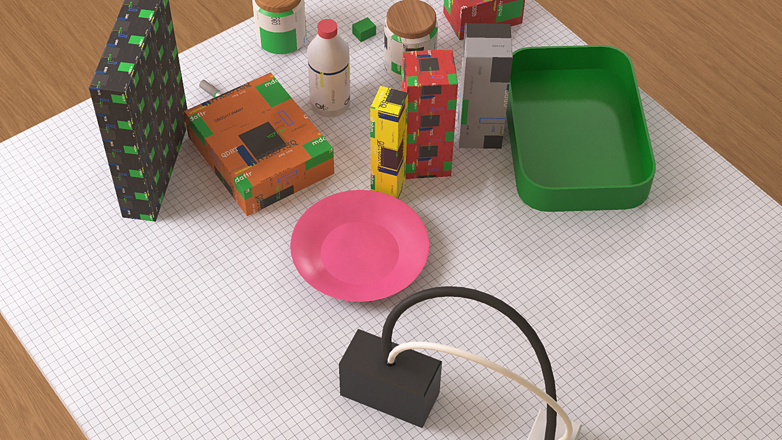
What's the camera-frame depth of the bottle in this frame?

Approx. 1.94 meters

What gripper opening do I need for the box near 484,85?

Approx. 0.07 meters

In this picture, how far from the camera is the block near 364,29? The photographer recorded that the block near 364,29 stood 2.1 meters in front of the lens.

2.1 meters

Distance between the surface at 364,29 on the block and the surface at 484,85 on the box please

Approx. 0.32 meters

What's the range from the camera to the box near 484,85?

Approx. 1.86 meters

